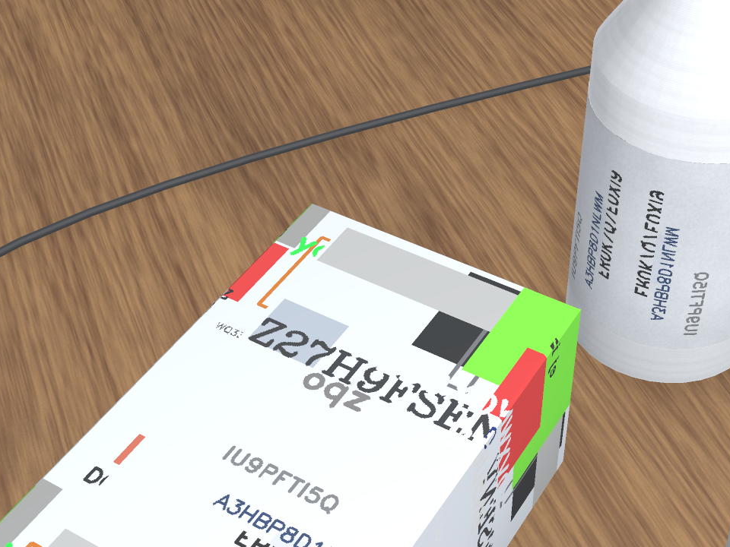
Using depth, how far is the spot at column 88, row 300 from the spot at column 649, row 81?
Approximately 19.8 centimeters.
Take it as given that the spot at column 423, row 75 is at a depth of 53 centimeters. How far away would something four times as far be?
212 centimeters.
